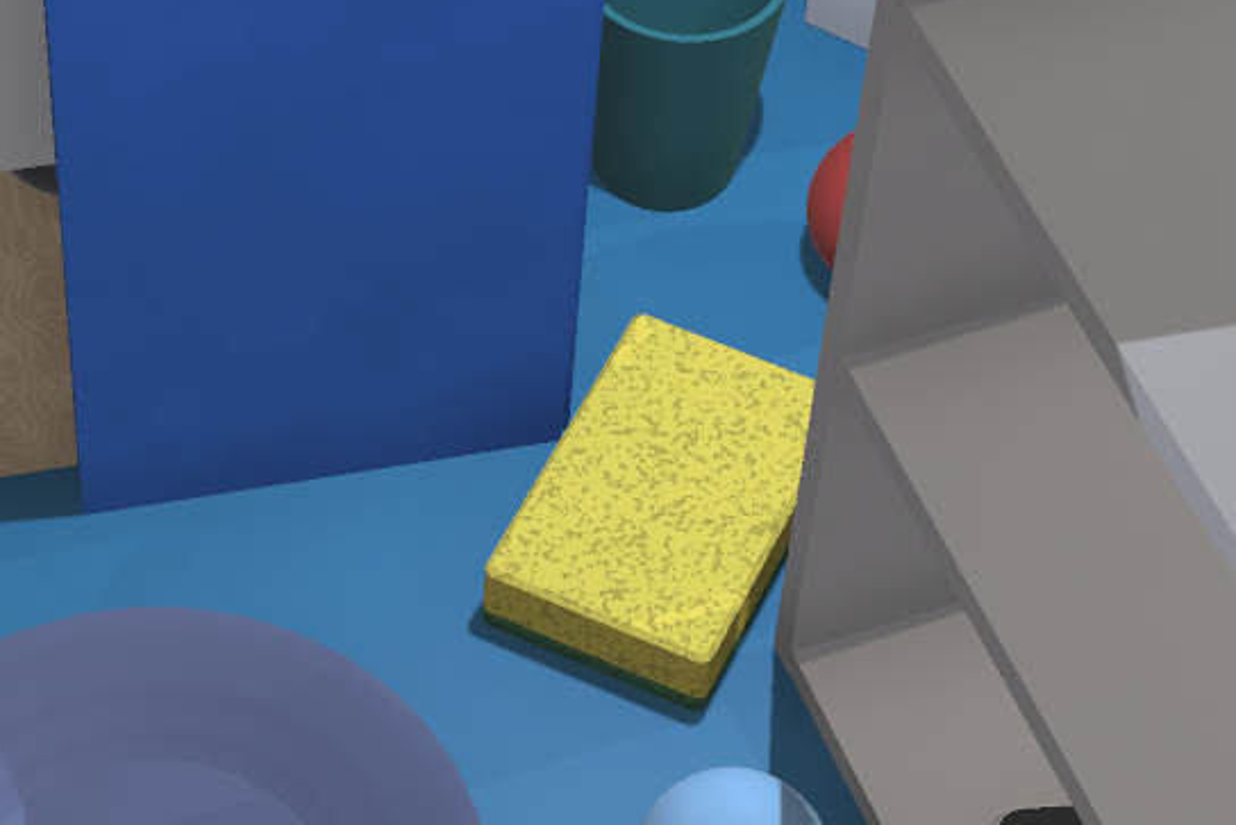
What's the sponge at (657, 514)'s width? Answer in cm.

7.7 cm

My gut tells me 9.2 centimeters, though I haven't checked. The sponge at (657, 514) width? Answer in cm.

7.7 cm

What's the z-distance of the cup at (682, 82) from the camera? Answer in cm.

125.3 cm

